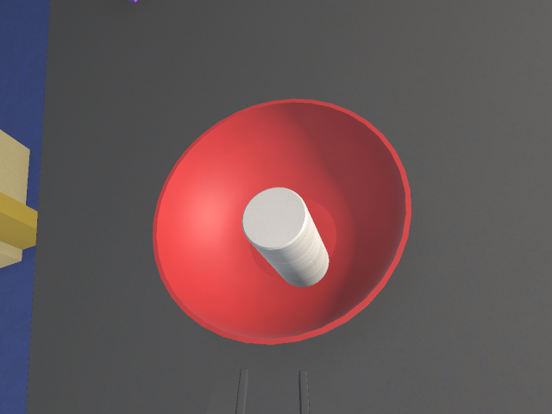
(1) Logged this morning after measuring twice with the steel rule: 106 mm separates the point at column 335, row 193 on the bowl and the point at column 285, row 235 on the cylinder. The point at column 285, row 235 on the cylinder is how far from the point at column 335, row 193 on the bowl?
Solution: 106 mm
